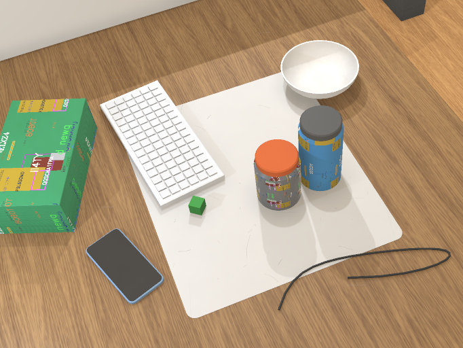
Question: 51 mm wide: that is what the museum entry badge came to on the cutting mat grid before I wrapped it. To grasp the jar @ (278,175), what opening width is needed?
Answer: roughly 76 mm

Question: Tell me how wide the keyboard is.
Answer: roughly 130 mm

